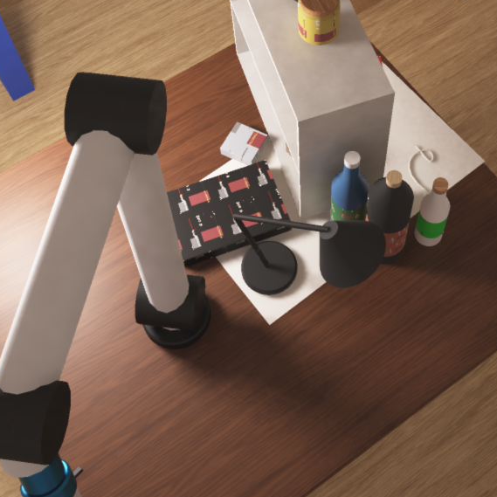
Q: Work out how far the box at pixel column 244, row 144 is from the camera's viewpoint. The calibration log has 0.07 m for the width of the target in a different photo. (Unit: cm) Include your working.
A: True span ~ 8.4 cm
Edges: (228, 137), (260, 151)
Span in the image = sqrt((260 - 228)**2 + (151 - 137)**2) = 35 px
Focal length ~ 900 px
Distance = focal length * true span / span in the image = 900 * 8.4 / 35 = 216.0 cm
